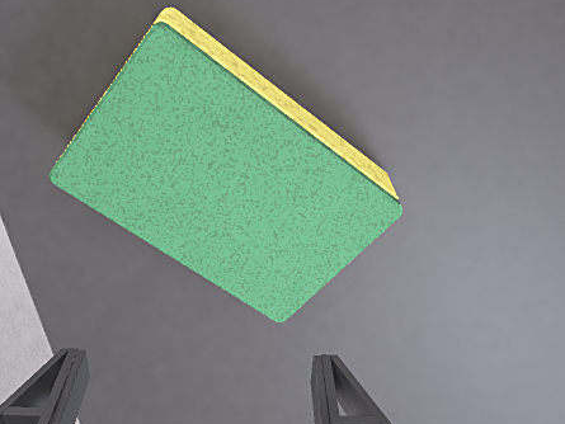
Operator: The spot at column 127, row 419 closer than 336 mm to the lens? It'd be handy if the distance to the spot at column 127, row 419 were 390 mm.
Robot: yep
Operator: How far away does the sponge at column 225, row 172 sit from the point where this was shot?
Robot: Roughly 185 mm.
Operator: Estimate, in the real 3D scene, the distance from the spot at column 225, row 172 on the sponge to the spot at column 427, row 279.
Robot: I get 110 mm.
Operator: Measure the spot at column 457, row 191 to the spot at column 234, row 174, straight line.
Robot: Somewhere around 92 mm.
